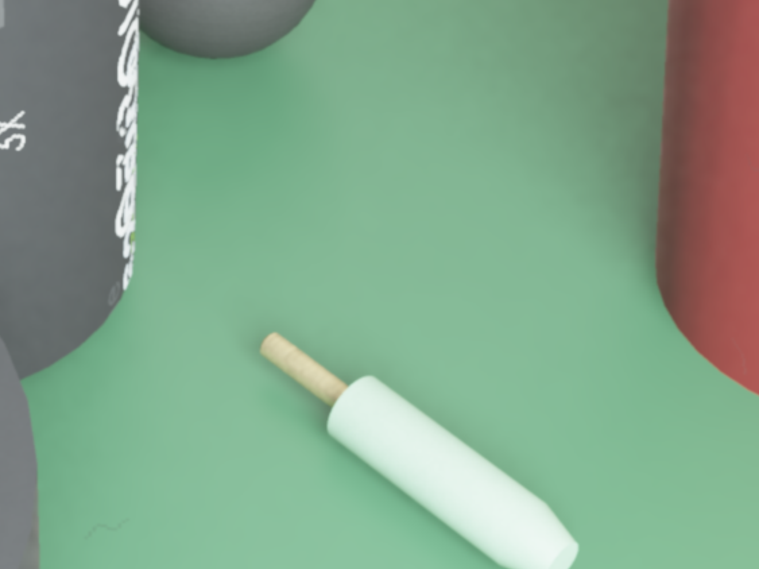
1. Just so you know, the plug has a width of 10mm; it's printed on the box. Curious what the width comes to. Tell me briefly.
10mm wide.
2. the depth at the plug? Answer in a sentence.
The camera is 283mm from the plug.
